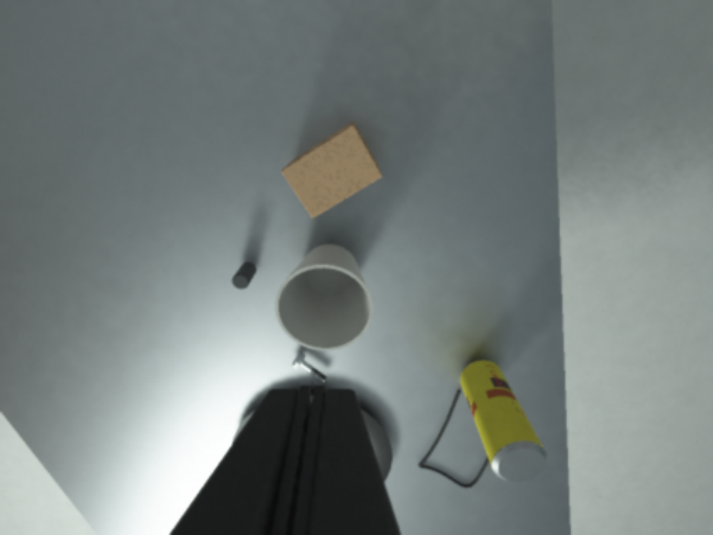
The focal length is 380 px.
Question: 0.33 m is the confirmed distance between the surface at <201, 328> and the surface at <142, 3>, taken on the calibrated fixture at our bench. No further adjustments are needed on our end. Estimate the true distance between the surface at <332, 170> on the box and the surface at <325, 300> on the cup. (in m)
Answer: 0.165 m

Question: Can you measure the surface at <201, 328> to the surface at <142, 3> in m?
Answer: 0.33 m

